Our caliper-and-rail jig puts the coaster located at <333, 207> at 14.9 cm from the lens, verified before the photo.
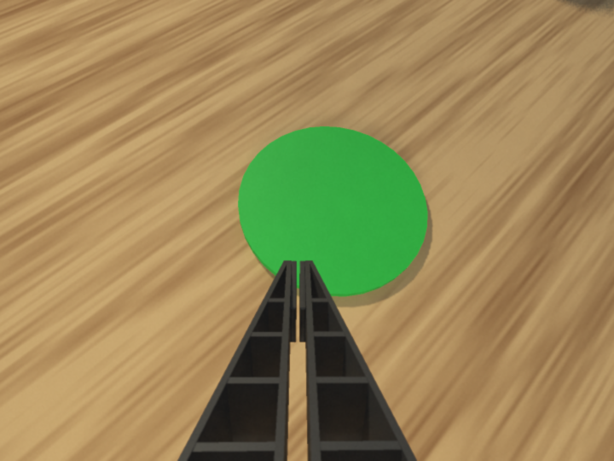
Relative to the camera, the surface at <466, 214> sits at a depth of 15.7 cm.
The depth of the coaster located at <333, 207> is 14.9 cm.
